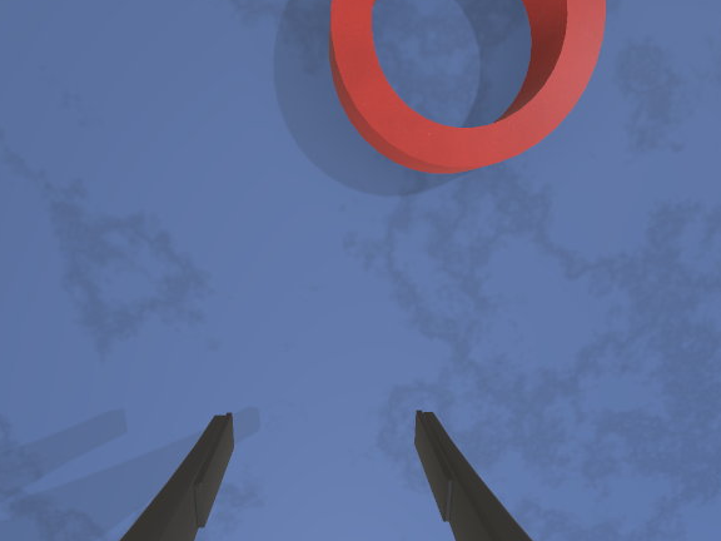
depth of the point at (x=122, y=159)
6.2 inches
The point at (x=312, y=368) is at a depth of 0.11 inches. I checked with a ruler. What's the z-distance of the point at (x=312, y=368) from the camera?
Roughly 7.2 inches. The 0.11 inches figure must have the wrong number or unit.
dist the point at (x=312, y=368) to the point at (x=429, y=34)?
6.5 inches
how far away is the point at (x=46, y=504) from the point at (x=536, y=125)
11.7 inches
